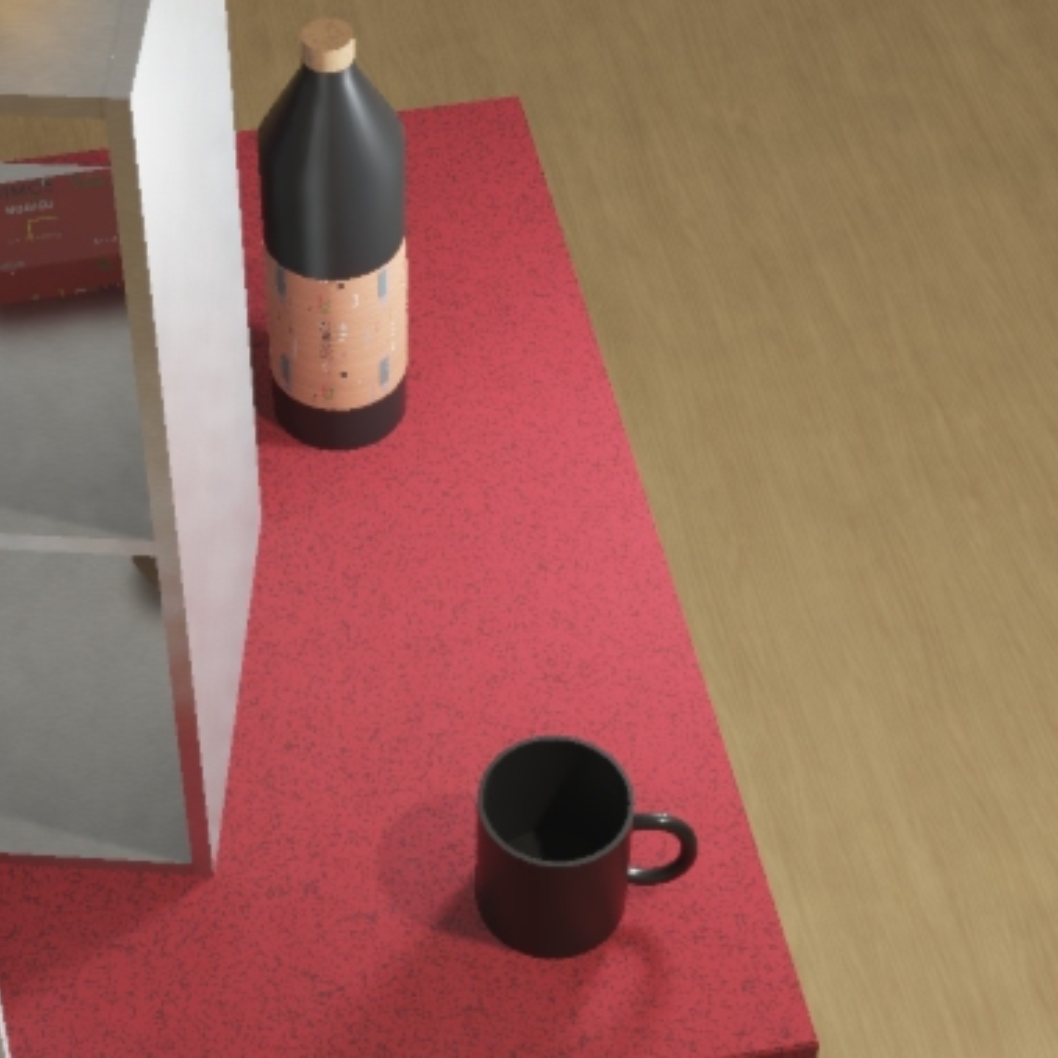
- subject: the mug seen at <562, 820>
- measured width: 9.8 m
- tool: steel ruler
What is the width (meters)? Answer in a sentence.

I think there's been a mix-up: it looks like 0.11 m, not 9.8 m.

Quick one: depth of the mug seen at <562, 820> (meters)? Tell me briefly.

1.55 m or so.

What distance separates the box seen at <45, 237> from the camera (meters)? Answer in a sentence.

The depth is 1.44 m.

